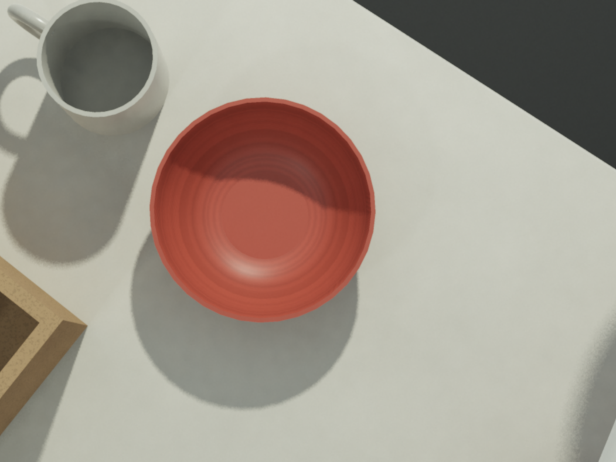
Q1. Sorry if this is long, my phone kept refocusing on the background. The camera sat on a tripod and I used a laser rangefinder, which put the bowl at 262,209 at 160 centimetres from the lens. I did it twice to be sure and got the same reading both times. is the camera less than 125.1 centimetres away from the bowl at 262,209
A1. no

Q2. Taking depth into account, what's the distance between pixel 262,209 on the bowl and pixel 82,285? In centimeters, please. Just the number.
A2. 17.5

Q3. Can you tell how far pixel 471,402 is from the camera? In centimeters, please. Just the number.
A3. 159

